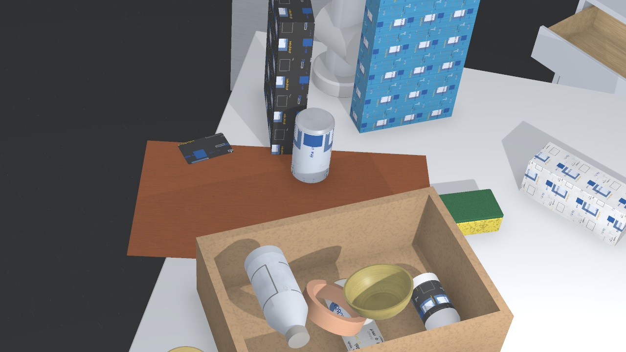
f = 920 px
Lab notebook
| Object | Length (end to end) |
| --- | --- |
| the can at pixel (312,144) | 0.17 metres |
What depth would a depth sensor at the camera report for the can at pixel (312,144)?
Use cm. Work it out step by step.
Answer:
Real size ~ 17.0 cm (from the question)
Edges: (307, 182), (316, 108)
Size in pixels = sqrt((316 - 307)**2 + (182 - 108)**2) = 75 px
Distance = focal length * real size / size in pixels = 920 * 17.0 / 75 = 208.5 cm
